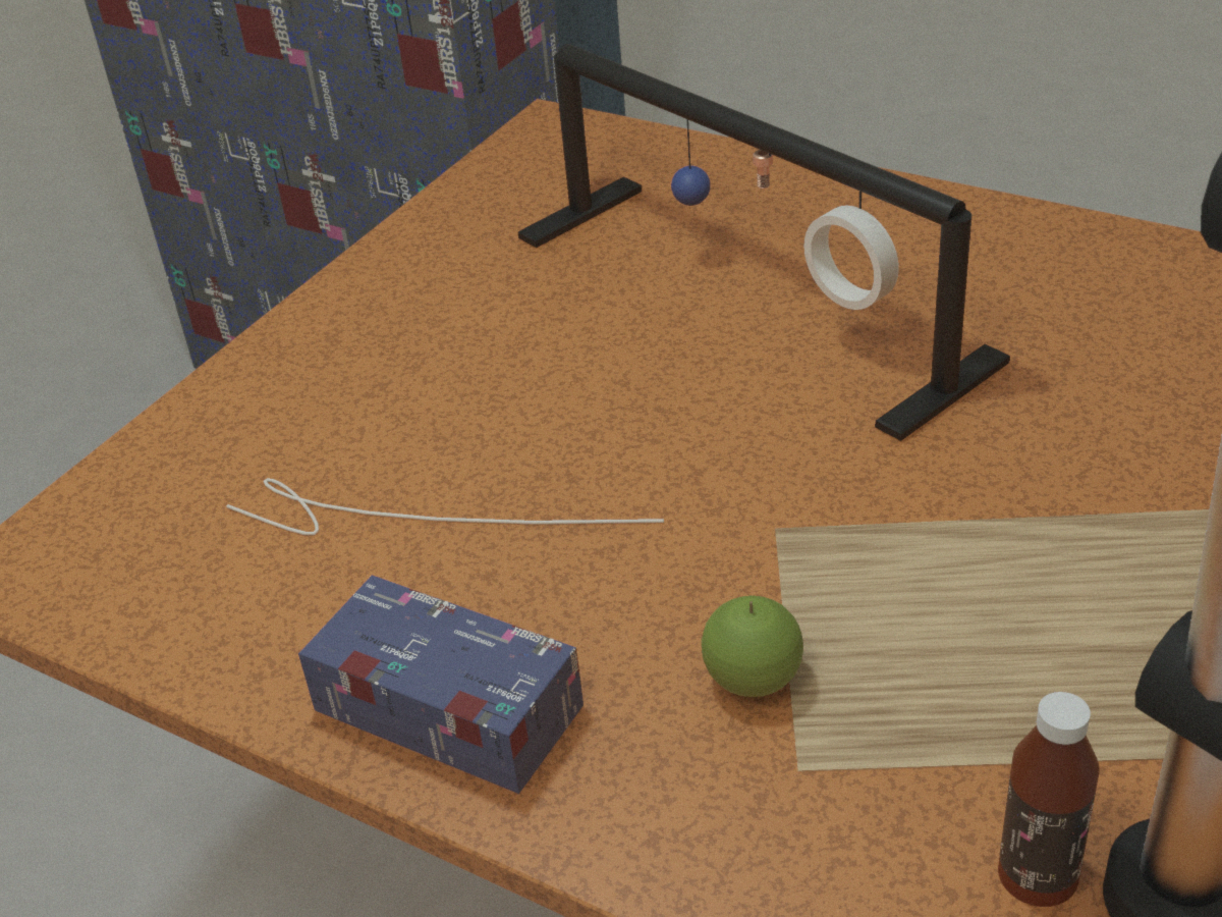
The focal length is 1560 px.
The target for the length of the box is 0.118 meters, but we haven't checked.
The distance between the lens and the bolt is 1.473 meters.
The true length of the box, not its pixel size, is 0.199 meters.
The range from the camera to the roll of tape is 1.387 meters.
